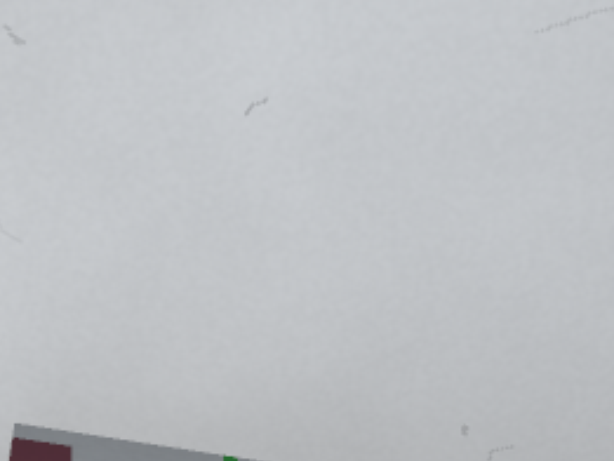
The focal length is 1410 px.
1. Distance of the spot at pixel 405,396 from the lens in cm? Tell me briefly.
I'd estimate 13.5 centimeters.
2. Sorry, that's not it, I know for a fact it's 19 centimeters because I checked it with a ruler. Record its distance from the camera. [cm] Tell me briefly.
The depth is 19 centimeters.
